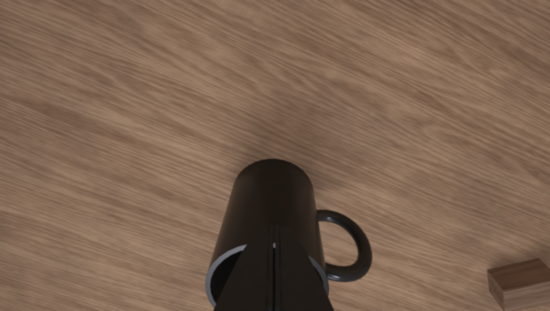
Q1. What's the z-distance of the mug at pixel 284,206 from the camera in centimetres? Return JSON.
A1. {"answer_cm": 19.2}

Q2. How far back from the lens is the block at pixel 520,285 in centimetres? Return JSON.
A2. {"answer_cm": 27.4}

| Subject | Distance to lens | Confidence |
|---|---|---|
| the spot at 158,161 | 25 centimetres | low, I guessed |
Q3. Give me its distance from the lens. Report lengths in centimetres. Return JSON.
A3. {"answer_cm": 25.6}

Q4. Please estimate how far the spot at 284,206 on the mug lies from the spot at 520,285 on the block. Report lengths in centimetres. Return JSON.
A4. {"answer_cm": 24.9}

